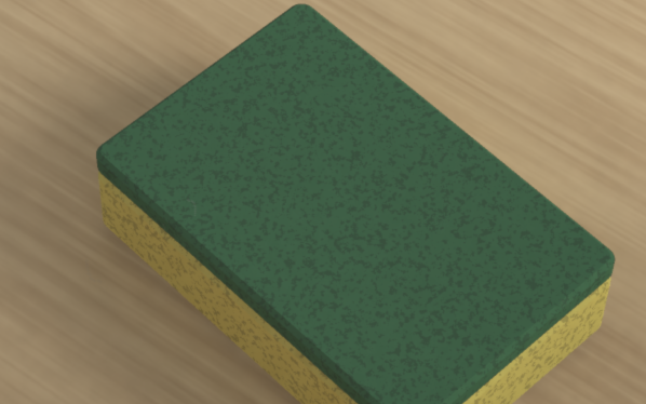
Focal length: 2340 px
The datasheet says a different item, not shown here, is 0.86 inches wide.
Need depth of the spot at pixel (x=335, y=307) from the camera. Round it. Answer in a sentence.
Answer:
The camera is 18 inches from the spot at pixel (x=335, y=307).
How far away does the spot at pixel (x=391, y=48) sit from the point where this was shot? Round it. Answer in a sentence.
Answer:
It's about 20 inches away.
